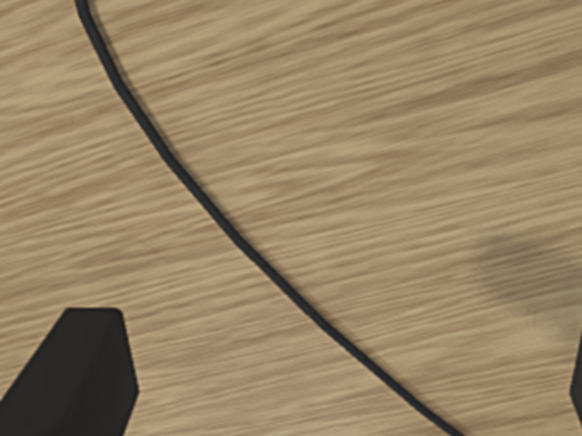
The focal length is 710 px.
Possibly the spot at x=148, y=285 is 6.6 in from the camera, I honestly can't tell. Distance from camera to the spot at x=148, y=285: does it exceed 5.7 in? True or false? True
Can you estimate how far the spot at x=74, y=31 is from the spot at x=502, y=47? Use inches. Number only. 4.3
